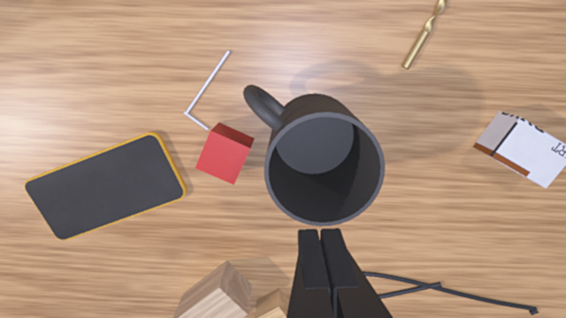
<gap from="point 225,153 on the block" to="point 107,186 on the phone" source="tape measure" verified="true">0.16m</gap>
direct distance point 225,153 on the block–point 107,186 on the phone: 0.16m.
